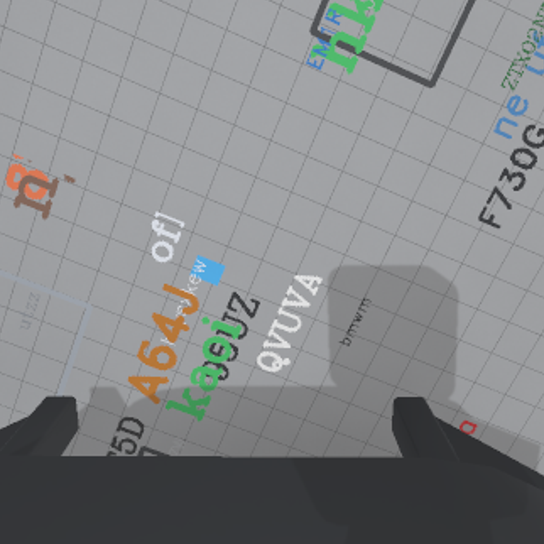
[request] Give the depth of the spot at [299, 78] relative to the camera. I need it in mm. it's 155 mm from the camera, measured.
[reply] 155
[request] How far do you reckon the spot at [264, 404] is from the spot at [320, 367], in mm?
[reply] 28
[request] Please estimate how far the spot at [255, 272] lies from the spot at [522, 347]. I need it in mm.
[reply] 110
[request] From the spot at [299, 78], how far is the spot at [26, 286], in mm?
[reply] 129
